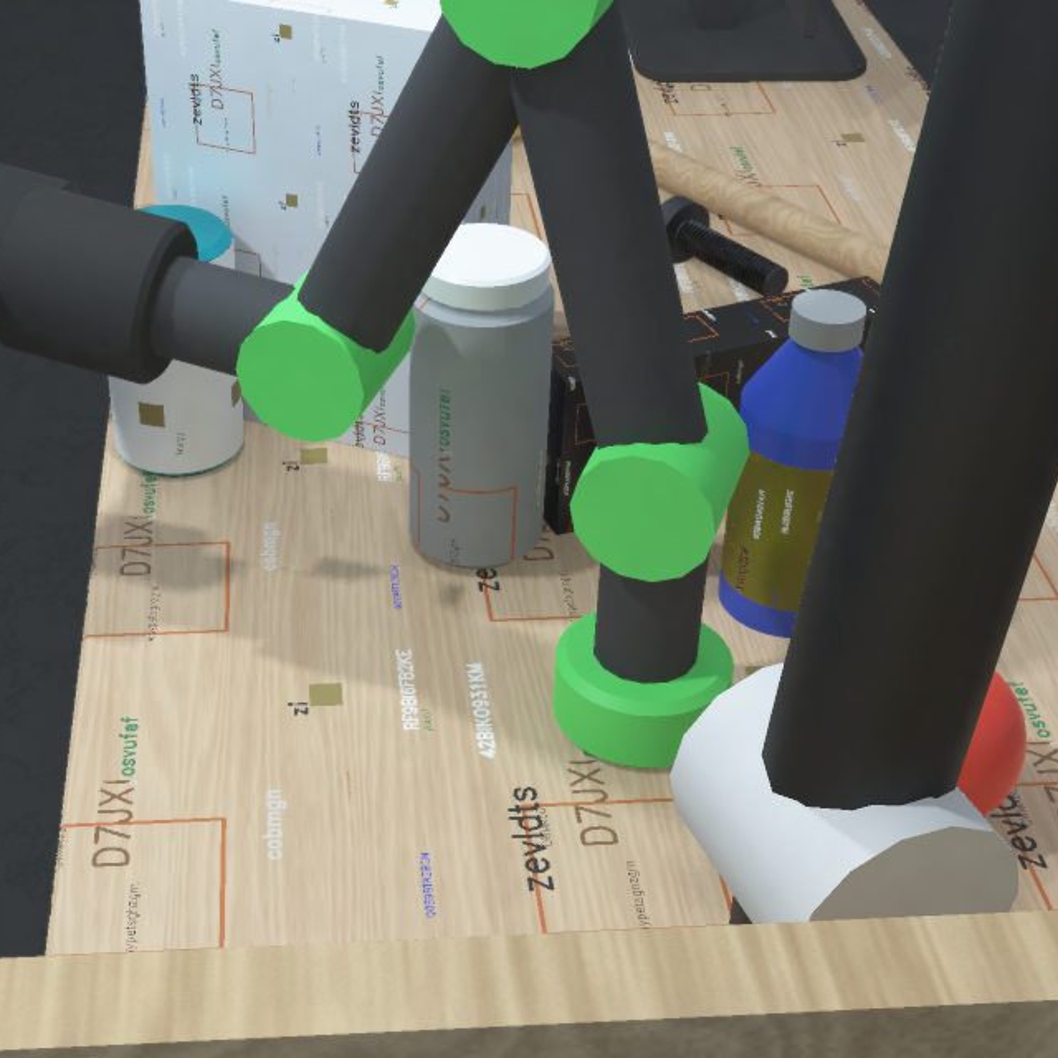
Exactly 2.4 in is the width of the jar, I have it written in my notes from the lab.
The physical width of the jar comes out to 2.4 in.
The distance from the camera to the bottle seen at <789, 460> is 31.1 in.
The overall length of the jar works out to 6.2 in.
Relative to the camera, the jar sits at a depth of 32.5 in.
